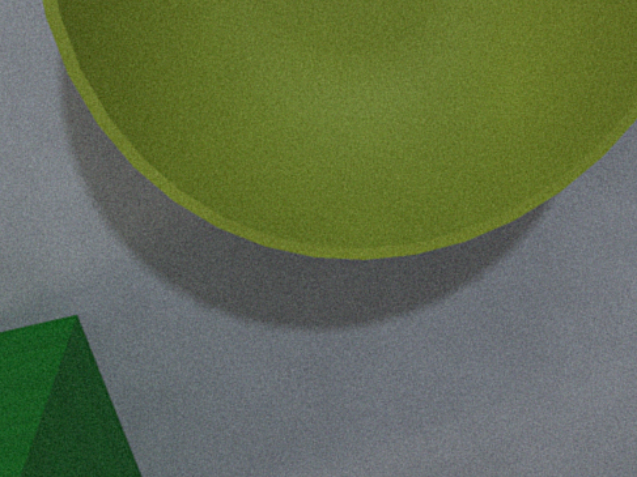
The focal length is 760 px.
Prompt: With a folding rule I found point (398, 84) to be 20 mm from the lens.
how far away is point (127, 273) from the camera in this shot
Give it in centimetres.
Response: 22.5 cm

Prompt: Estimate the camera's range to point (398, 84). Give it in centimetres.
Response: 20 mm can't be right. It looks like about 20.4 cm.

